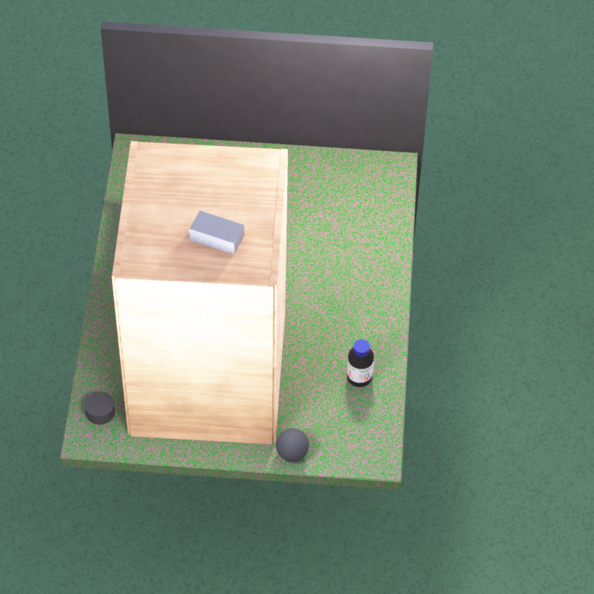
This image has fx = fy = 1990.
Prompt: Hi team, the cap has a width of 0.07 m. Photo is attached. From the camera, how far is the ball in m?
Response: 4.71

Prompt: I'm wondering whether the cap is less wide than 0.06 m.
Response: no

